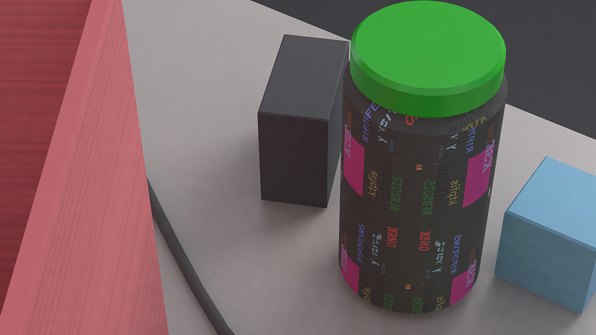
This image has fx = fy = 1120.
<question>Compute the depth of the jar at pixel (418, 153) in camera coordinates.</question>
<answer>About 44.7 cm</answer>
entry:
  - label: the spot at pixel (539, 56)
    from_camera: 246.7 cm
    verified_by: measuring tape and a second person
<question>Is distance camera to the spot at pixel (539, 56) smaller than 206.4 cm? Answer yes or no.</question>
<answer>No</answer>
